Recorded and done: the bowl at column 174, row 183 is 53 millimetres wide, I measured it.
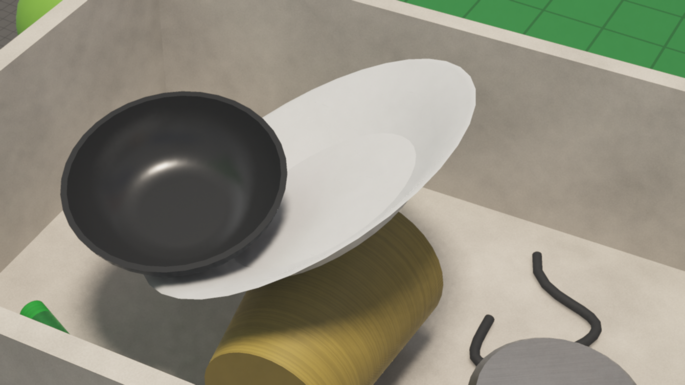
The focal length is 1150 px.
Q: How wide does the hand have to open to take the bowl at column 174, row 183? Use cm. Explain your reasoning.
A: Real span ≈ 5.3 cm, as given
So the width is 5.3 cm.
